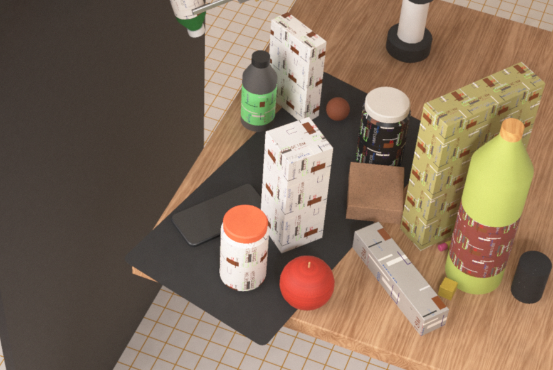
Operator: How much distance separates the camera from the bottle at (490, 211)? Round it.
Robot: about 1.7m
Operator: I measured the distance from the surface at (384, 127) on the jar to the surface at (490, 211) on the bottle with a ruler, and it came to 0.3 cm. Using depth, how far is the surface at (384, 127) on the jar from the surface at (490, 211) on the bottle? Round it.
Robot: 0.3 cm can't be right. It looks like about 0.3m.
